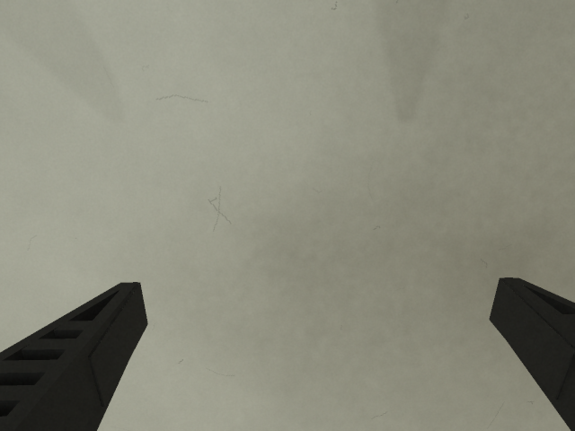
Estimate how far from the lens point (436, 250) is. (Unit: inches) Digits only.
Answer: 6.4
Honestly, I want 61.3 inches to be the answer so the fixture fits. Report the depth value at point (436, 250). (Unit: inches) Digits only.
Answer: 6.4
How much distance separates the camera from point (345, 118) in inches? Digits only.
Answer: 5.5
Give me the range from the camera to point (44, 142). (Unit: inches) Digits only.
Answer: 5.6
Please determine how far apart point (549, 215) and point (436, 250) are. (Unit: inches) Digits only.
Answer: 1.9
